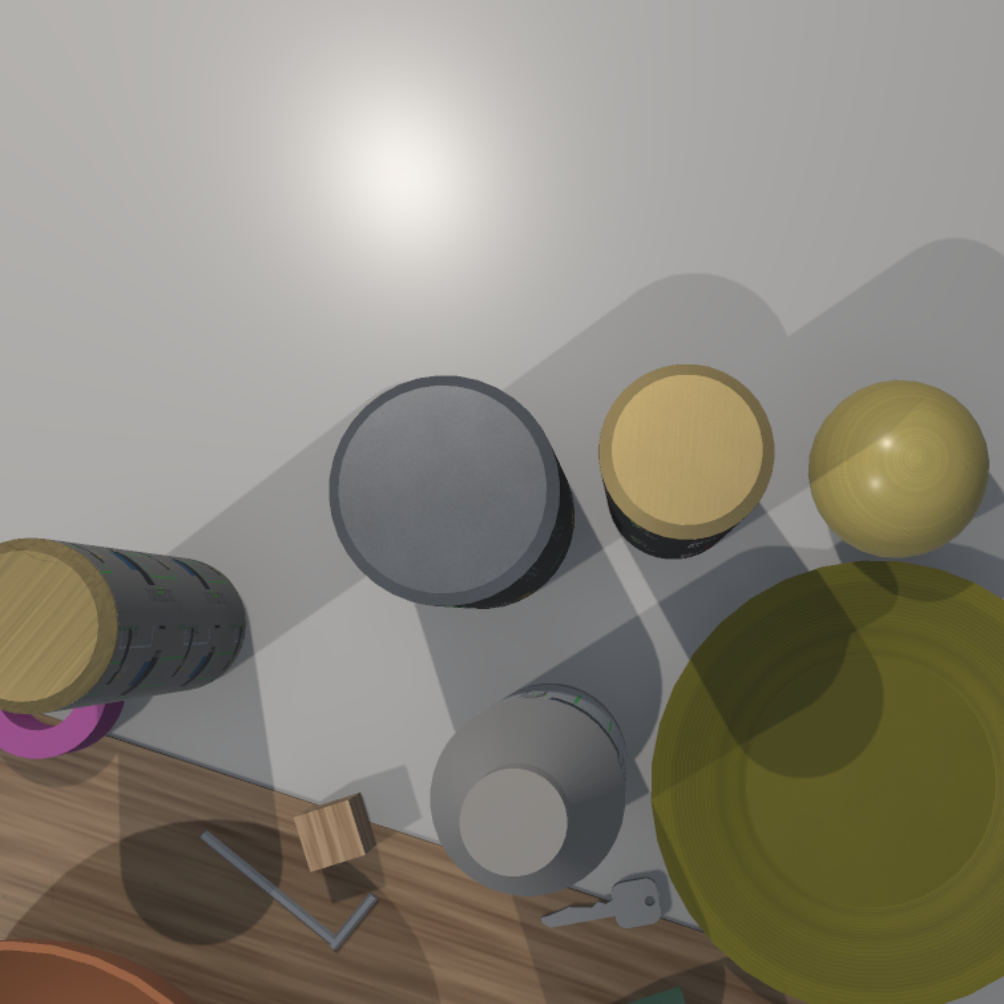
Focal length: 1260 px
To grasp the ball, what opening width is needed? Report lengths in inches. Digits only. 2.5
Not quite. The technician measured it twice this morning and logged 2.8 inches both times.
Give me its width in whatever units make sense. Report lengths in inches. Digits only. 2.8
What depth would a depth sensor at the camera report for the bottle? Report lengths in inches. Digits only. 15.4
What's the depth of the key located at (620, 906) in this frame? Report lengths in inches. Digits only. 21.9
